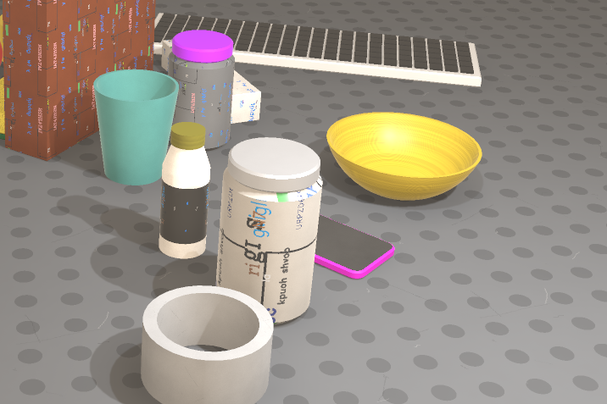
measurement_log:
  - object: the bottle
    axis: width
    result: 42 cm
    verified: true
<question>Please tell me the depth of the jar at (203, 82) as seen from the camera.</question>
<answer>1173 millimeters or so.</answer>
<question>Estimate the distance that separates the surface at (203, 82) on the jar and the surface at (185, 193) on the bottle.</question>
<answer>They're about 217 millimeters apart.</answer>
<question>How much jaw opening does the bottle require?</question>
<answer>Roughly 42 millimeters. The 42 cm figure must have the wrong number or unit.</answer>
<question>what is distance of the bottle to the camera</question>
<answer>Approximately 981 millimeters.</answer>
